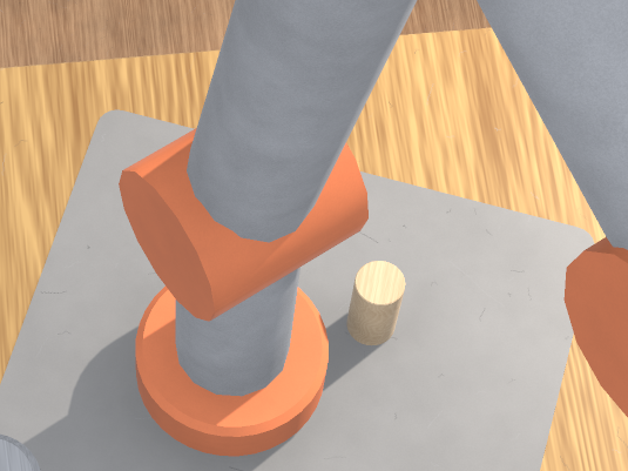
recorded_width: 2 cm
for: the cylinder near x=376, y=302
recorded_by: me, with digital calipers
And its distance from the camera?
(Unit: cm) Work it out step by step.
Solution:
True size = 2.0 cm, as given
Opposite edges: (351, 298), (399, 307)
Size in pixels = √((399 − 351)² + (307 − 298)²) = 49 px
Focal length ≈ 1910 px
Depth = focal length × true size ÷ size in pixels = 1910 × 2.0 ÷ 49 = 78.0 cm
